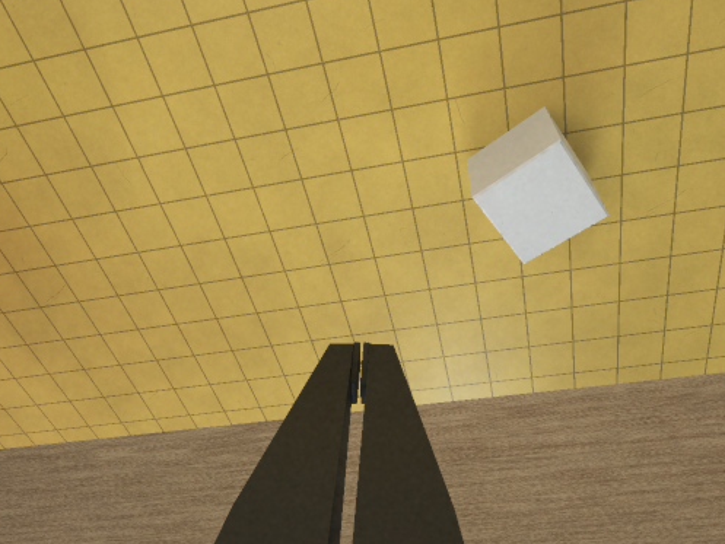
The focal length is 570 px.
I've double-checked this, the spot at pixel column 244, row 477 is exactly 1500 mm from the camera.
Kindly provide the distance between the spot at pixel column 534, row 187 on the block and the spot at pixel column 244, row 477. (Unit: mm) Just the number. 1447
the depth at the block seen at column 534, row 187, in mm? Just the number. 225
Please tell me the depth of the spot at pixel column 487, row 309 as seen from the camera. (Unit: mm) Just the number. 310
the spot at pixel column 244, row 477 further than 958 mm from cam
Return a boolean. True
